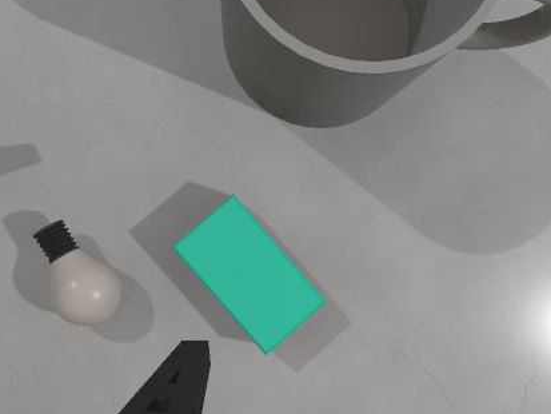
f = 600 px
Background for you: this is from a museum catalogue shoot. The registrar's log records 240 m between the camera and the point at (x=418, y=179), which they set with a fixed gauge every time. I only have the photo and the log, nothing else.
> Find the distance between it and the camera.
That 240 m doesn't fit this picture. I'd estimate 242mm.
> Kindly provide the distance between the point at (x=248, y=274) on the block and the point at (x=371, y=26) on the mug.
109mm or so.
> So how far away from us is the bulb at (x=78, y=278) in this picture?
The camera is 210mm from the bulb at (x=78, y=278).
